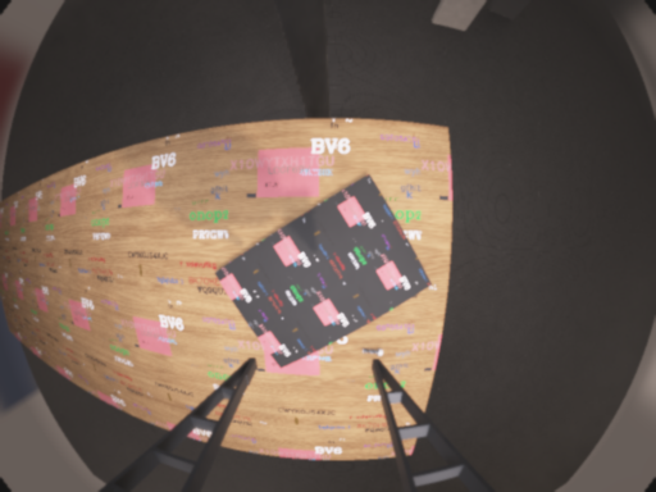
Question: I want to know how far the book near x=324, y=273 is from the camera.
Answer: Roughly 280 millimetres

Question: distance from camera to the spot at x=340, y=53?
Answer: Roughly 984 millimetres

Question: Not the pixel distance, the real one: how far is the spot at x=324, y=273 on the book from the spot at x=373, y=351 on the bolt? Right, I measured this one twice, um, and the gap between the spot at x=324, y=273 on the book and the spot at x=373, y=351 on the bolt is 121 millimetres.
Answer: 121 millimetres

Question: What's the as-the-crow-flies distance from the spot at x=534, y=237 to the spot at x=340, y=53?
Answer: Roughly 1420 millimetres

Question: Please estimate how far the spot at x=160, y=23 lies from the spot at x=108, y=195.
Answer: Roughly 1812 millimetres

